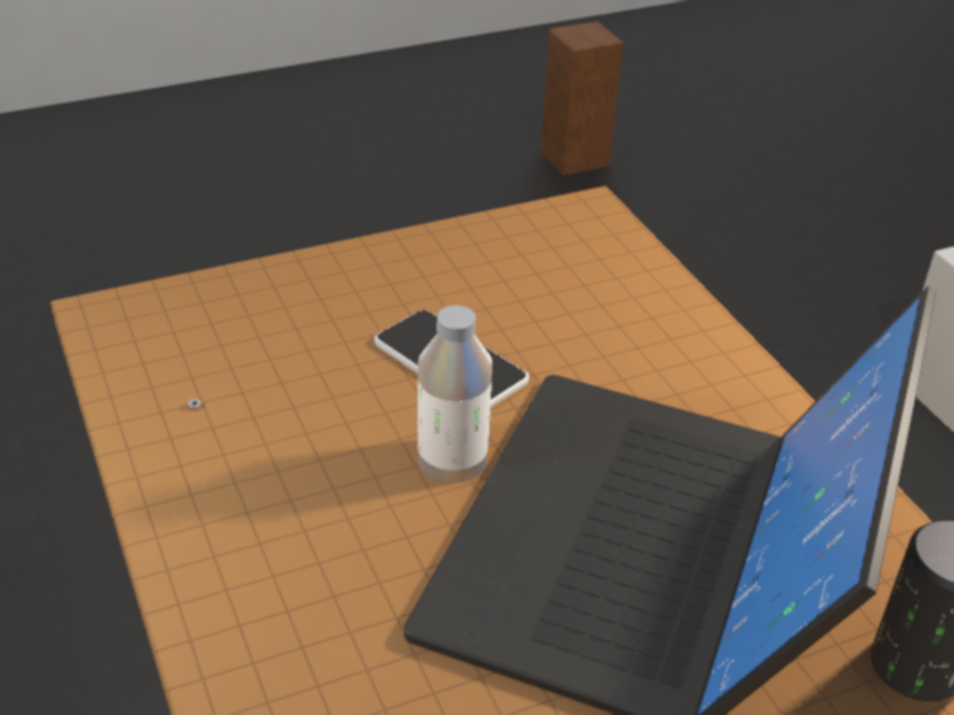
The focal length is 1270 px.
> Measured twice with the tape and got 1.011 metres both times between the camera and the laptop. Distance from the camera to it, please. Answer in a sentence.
The camera is separated from the laptop by 1.011 metres.
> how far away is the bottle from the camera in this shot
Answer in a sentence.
Measured from the camera, the bottle is 1.012 metres away.
